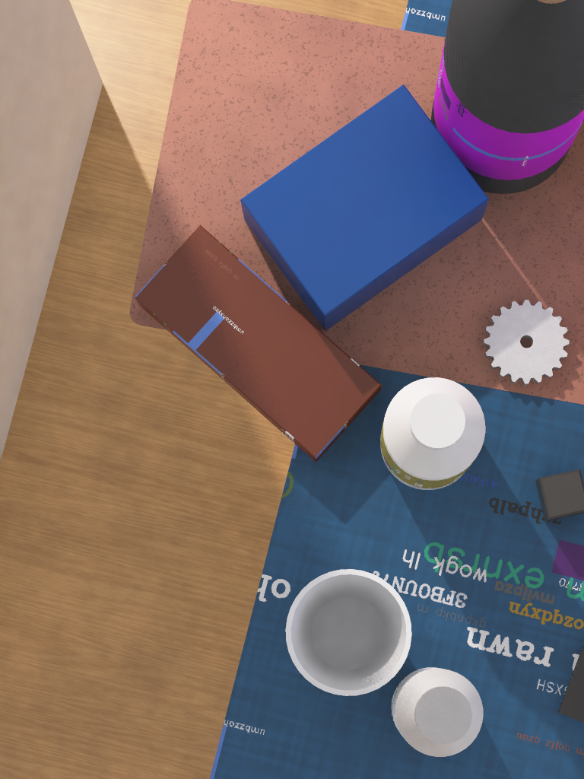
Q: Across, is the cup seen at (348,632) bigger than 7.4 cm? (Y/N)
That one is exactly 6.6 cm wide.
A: N
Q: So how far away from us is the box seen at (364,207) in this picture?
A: 117.7 cm
